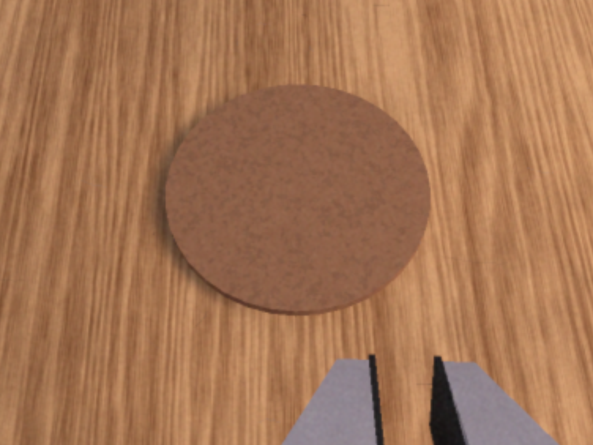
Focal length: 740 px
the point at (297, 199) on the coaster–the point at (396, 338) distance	59 mm
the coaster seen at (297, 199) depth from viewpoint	257 mm
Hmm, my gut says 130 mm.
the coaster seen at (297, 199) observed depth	257 mm
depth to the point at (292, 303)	238 mm
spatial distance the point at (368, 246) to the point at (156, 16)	135 mm
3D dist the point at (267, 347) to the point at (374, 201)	63 mm
